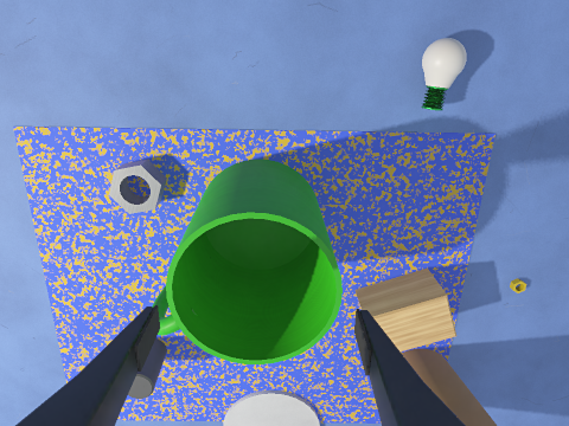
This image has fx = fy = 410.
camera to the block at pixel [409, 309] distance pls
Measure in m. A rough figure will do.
0.29 m
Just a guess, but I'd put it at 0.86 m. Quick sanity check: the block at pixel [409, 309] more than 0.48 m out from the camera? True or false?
false
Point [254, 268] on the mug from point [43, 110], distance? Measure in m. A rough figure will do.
0.18 m
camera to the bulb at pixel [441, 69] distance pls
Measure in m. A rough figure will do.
0.25 m
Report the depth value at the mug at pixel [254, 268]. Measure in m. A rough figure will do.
0.32 m
